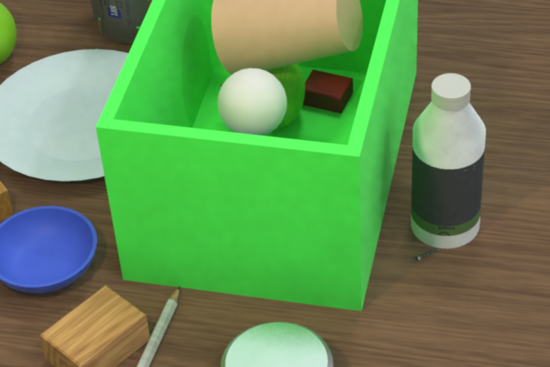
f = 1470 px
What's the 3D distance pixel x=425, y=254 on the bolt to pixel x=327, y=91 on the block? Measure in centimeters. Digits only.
20

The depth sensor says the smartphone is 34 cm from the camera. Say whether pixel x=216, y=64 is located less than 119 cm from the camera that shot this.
no

